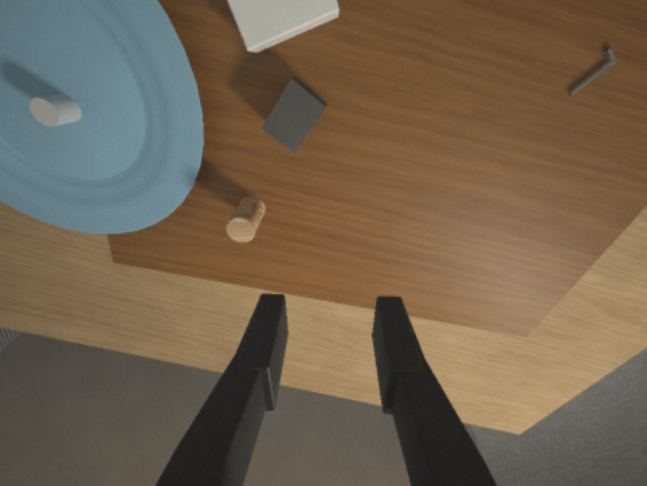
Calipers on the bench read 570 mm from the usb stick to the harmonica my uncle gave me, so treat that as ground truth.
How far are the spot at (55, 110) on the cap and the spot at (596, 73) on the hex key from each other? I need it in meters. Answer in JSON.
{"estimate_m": 0.412}

